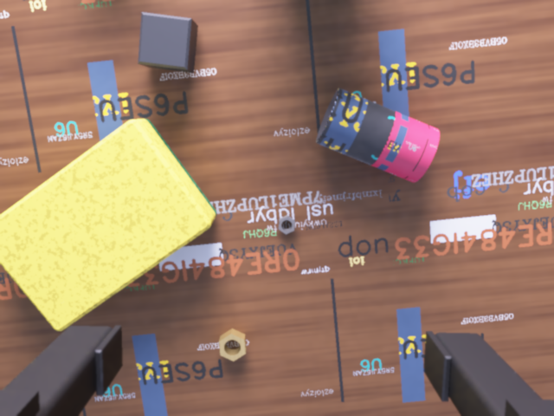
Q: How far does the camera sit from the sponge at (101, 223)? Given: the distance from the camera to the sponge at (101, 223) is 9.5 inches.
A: 9.5 inches
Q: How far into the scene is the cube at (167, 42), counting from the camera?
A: 9.1 inches
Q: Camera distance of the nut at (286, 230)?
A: 10.5 inches
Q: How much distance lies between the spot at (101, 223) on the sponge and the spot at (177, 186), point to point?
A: 1.5 inches
